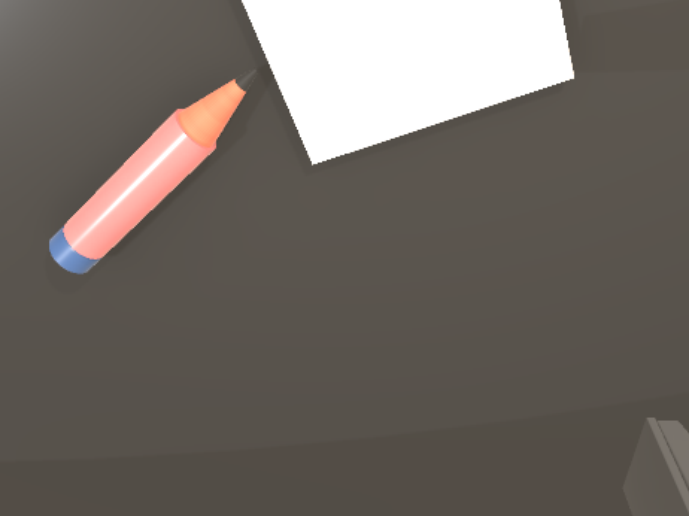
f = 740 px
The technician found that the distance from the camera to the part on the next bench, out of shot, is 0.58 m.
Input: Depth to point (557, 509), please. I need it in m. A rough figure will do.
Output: Close to 0.37 m.
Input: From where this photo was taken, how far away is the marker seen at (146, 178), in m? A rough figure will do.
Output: I'd estimate 0.26 m.
